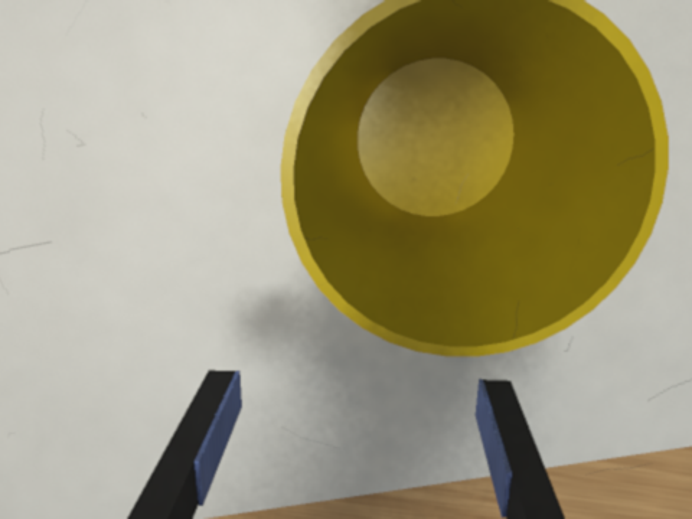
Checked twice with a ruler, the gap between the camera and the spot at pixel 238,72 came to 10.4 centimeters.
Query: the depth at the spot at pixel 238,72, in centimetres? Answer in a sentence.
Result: It's 10.4 centimeters, as stated.
